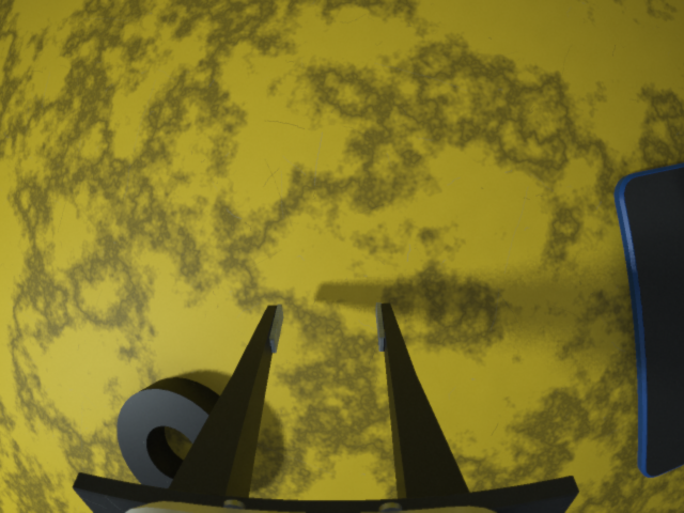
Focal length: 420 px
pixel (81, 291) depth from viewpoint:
208 millimeters
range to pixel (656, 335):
153 millimeters
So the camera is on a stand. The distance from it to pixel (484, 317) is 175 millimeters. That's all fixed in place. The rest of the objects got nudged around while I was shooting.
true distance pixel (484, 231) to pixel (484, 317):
38 millimeters
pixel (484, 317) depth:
175 millimeters
